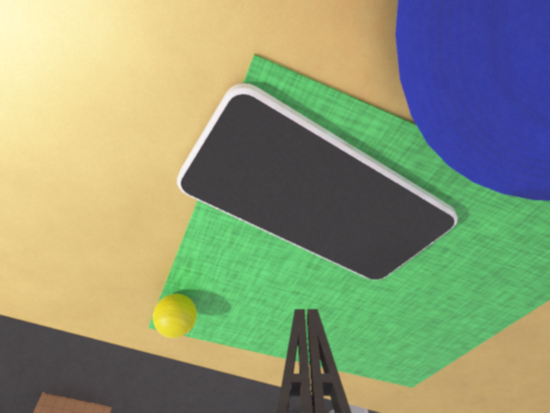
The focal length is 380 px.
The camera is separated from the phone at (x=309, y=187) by 0.21 meters.
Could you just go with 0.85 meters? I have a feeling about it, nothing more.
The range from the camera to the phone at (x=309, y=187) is 0.21 meters.
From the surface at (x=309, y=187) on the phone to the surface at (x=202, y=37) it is 0.092 meters.
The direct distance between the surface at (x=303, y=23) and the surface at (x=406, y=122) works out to 0.071 meters.
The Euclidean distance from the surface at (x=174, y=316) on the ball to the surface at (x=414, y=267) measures 0.171 meters.
